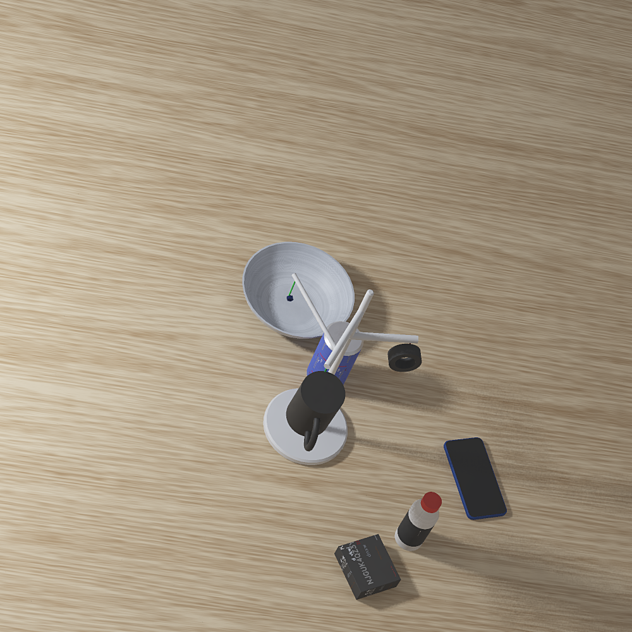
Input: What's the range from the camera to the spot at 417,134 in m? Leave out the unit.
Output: 3.32
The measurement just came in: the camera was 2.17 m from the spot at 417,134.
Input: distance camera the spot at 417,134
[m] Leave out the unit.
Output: 2.17
